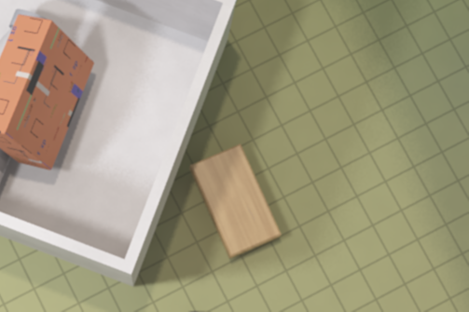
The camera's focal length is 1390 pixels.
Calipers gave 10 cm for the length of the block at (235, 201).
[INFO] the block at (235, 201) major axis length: 10 cm
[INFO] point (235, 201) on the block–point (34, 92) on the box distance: 23 cm
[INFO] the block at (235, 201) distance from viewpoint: 137 cm
